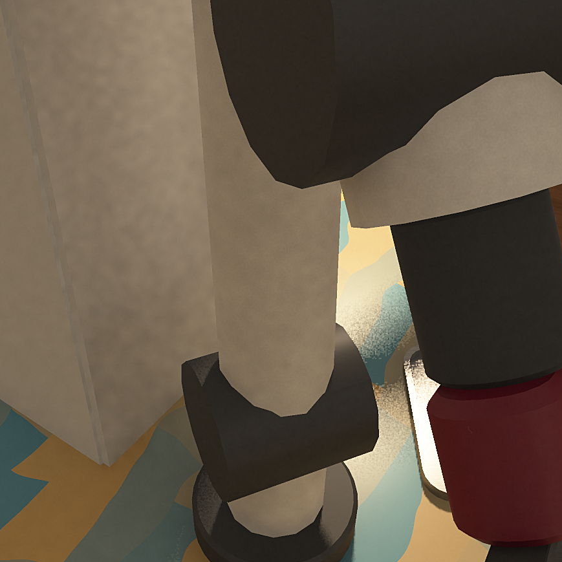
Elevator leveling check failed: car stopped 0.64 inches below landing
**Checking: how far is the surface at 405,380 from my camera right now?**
The camera is separated from the surface at 405,380 by 32.6 inches.

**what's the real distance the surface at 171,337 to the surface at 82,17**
The distance from the surface at 171,337 to the surface at 82,17 is 12.9 inches.

